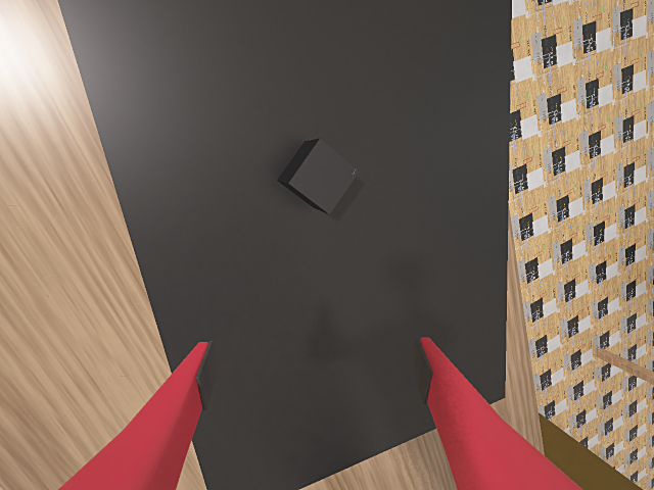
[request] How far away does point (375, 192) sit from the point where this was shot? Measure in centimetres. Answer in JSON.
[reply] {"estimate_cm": 37.4}
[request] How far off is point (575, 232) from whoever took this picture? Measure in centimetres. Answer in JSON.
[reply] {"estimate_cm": 160.6}
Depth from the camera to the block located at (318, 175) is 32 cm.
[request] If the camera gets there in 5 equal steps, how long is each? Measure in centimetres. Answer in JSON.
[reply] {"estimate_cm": 6.4}
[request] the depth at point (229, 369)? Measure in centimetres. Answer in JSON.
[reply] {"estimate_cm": 38.7}
